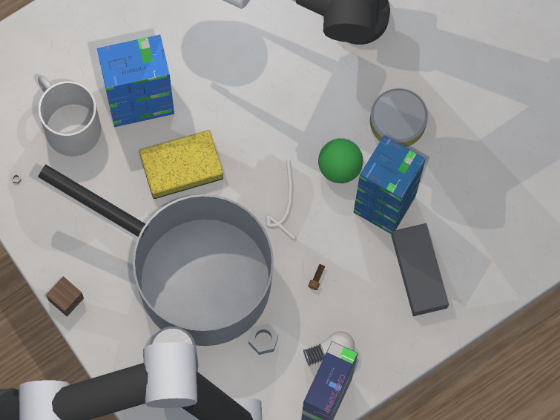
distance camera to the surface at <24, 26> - 10 ft
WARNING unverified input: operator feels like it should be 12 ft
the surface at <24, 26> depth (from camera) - 10 ft
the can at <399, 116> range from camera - 10 ft
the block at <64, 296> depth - 10 ft
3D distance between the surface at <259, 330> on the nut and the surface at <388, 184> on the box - 1 ft
